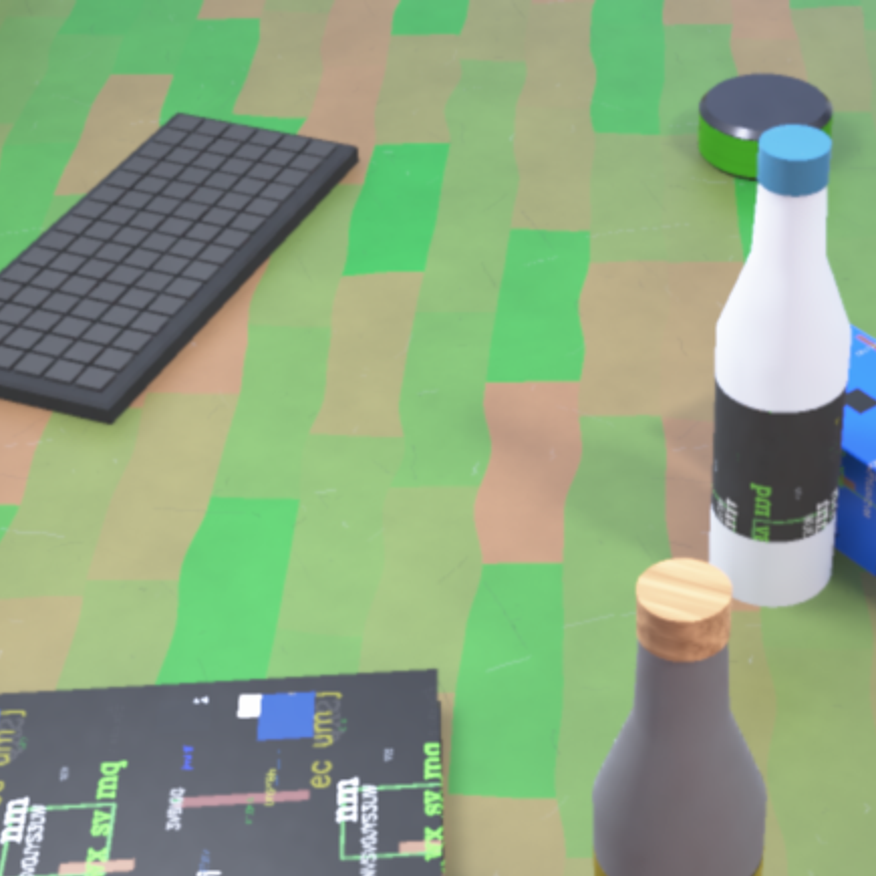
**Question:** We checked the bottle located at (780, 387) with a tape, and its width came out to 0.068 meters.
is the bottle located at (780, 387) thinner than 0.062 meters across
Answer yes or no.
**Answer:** no

